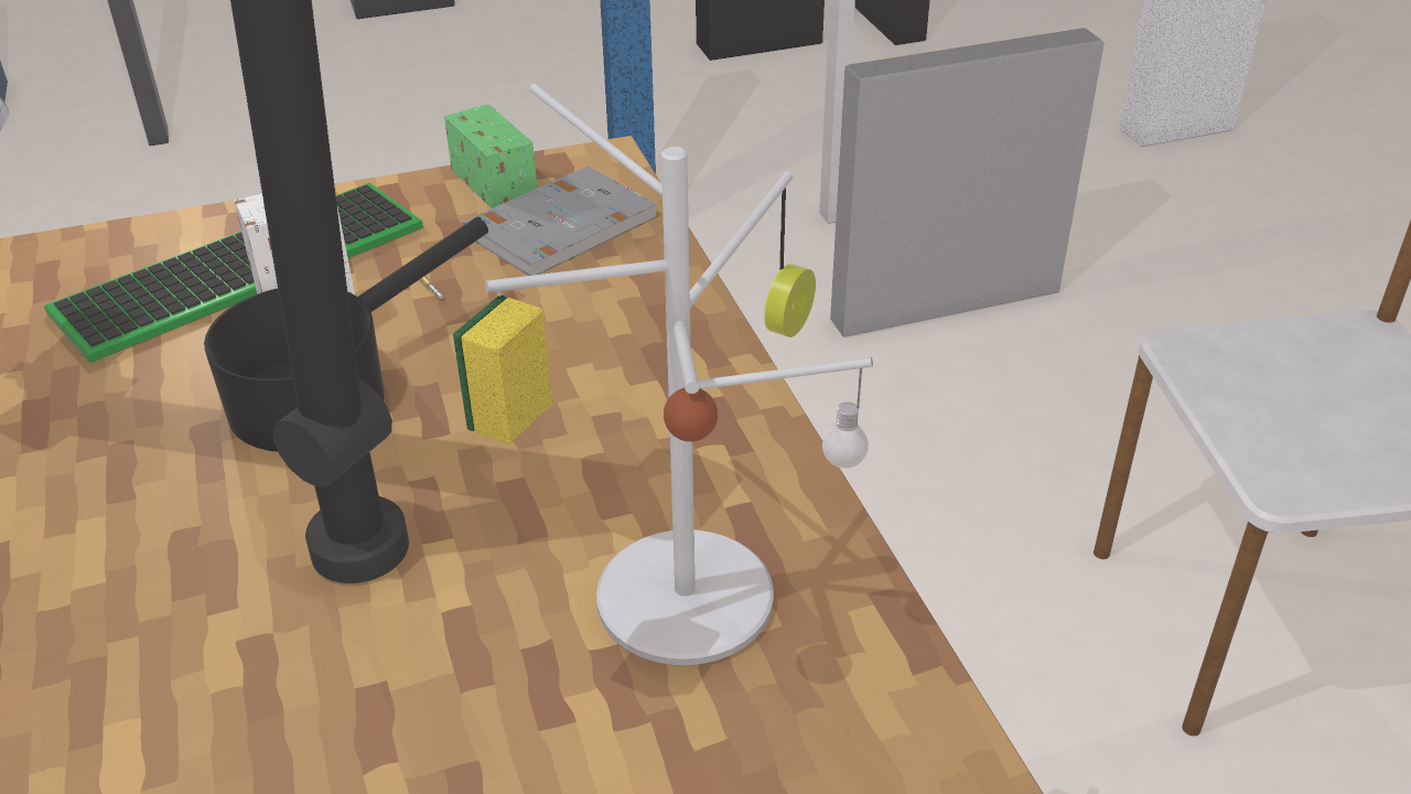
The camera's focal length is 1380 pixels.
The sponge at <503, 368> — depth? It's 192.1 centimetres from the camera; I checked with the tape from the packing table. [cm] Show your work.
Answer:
Distance from the camera ≈ 192.1 cm (given)
No estimate is needed, so the answer is 192.1 cm.
